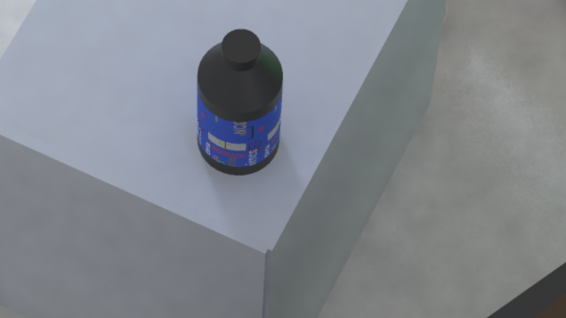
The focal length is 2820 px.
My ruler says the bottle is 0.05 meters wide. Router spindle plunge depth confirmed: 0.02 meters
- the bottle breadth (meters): 0.05
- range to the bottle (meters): 1.67
